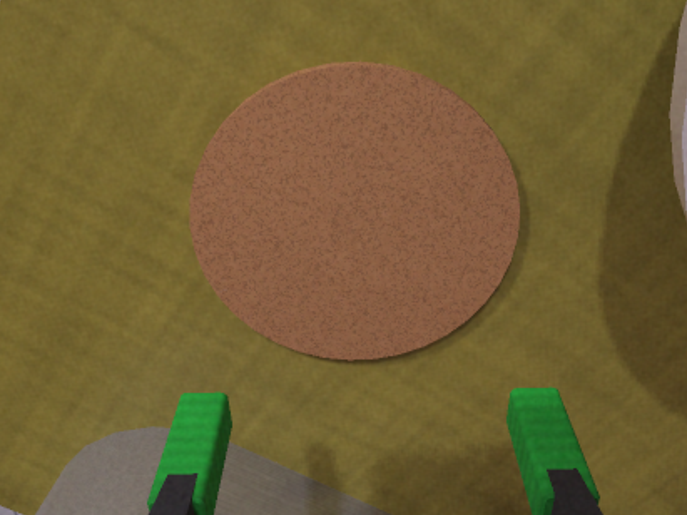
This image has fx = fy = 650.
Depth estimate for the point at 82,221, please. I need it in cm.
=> 18.3 cm
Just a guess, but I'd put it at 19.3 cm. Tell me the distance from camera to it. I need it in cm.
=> 18.3 cm
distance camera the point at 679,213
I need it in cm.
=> 18 cm
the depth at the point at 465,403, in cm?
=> 21.7 cm
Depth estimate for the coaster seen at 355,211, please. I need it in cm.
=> 17.6 cm
